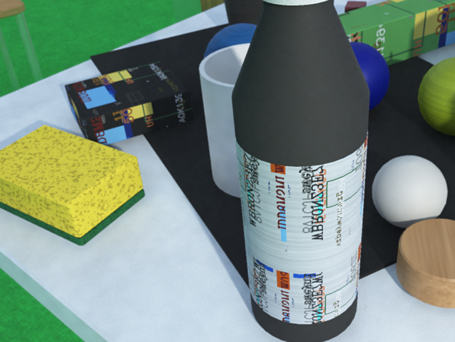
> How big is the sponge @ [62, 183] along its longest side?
It comes to about 0.098 m.
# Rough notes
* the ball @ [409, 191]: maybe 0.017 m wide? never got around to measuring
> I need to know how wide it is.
Around 0.041 m, I'd say.
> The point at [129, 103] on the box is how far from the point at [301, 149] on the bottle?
~0.258 m
